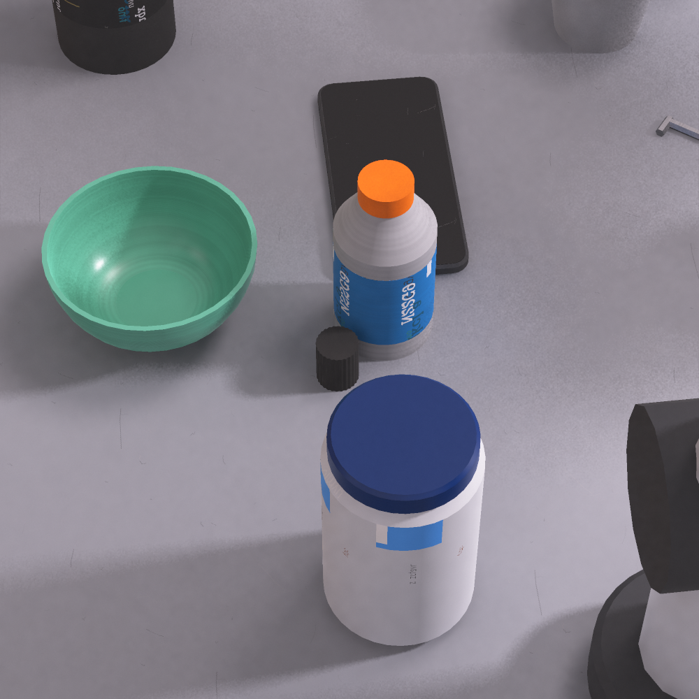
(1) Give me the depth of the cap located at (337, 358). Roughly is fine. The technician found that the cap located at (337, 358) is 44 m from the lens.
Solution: I think there's been a mix-up: it looks like 44 in, not 44 m.
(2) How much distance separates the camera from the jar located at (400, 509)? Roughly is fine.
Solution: about 37 in
